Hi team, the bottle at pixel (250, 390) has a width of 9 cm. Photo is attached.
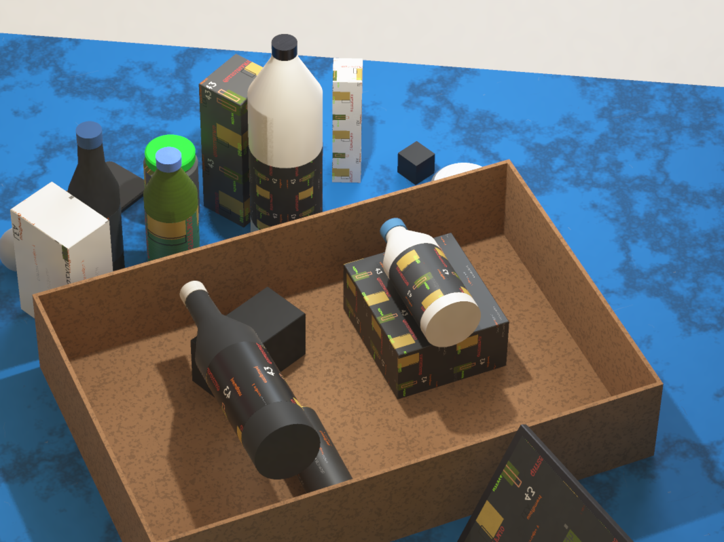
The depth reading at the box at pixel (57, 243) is 370 cm.
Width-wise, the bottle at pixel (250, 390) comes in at 9 cm.
